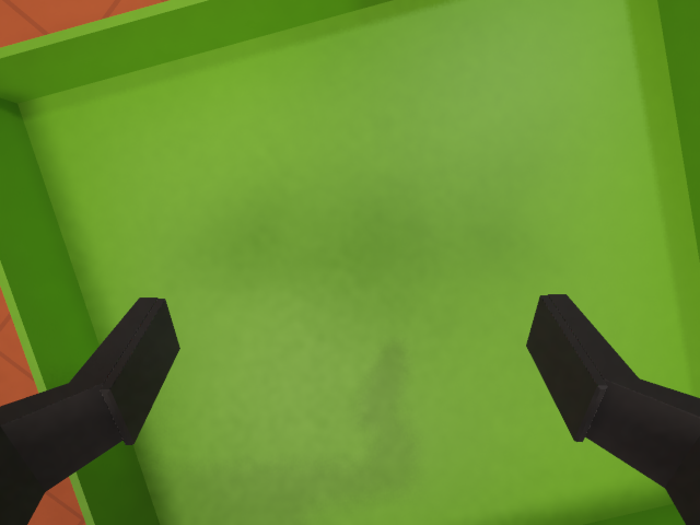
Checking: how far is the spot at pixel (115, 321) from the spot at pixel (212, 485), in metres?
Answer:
Around 0.077 metres.
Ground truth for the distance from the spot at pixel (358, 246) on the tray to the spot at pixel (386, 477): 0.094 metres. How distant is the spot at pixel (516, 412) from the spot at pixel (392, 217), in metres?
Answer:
It comes to 0.092 metres.
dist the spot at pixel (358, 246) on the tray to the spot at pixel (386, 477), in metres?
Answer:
0.094 metres
